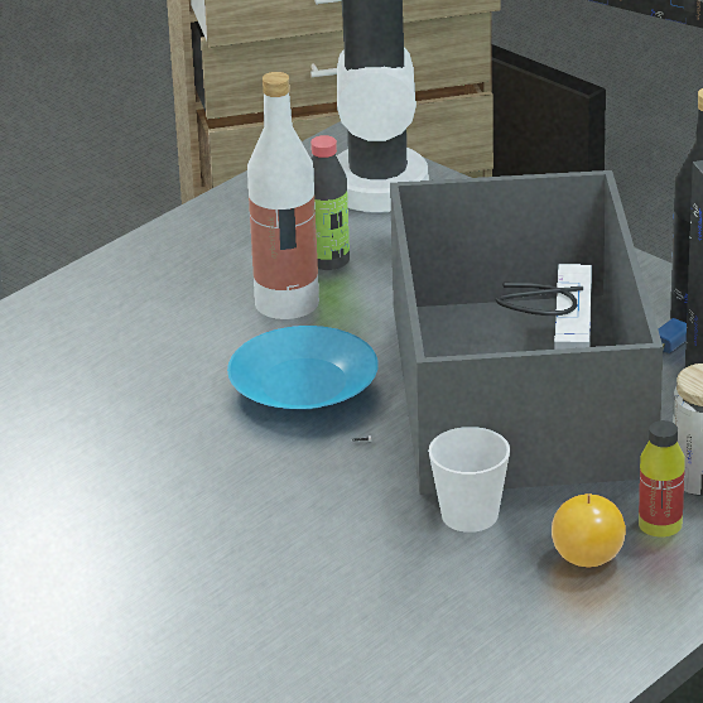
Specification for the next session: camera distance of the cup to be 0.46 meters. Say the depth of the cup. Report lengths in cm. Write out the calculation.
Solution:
Physical size ≈ 7.2 cm
Edges: (434, 479), (504, 479)
Size in pixels = 504 - 434 = 70 px
Focal length ≈ 2780 px
Distance = focal length × physical size / size in pixels = 2780 × 7.2 / 70 = 285.9 cm
